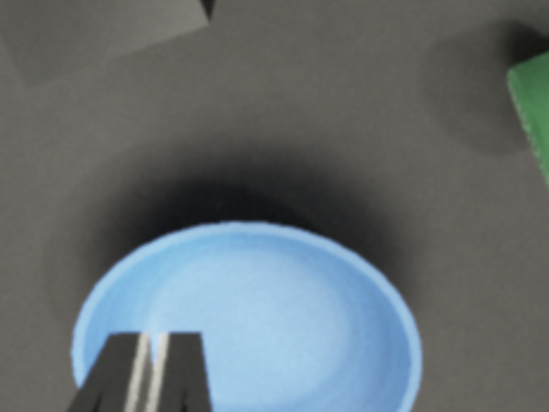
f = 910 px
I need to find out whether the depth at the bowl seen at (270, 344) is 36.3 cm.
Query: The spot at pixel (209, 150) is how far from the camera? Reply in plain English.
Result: 26.3 cm or so.
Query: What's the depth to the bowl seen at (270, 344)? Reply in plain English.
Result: 29.5 cm, roughly.
